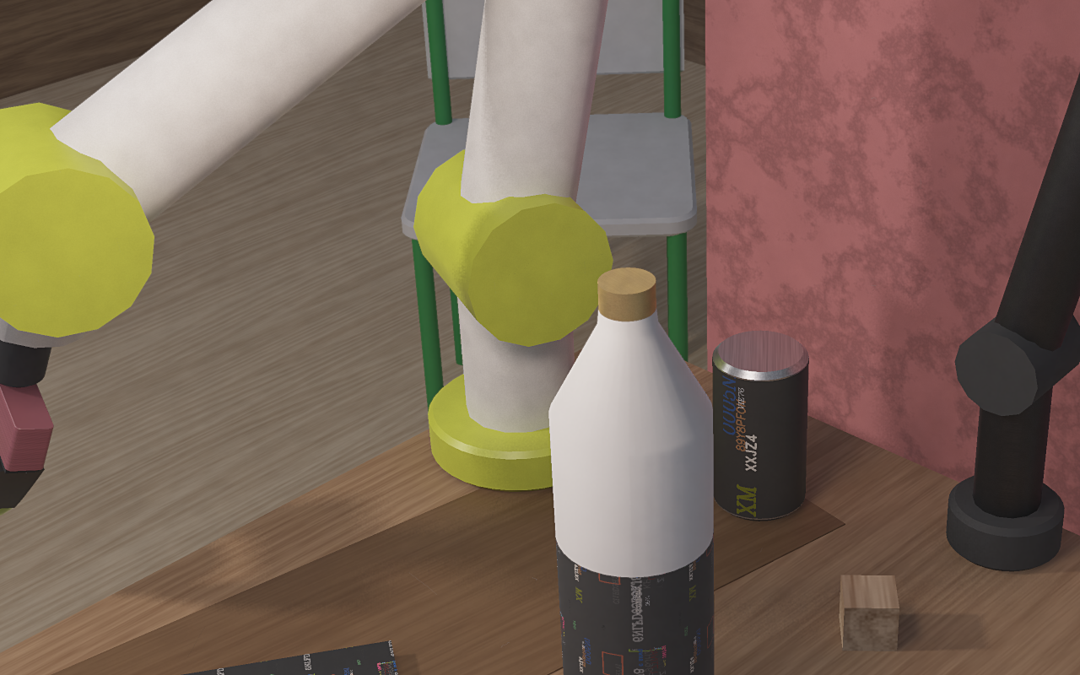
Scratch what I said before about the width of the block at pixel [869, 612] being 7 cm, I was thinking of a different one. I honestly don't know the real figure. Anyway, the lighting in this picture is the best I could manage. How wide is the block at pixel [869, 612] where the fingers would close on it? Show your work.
Distance ≈ 111.3 cm
Edge pixels: (839, 613), (899, 613)
Size in the image = 899 − 839 = 60 px
Focal length ≈ 1780 px
Real size = distance × size in the image / focal length = 111.3 × 60 / 1780 = 3.8 cm
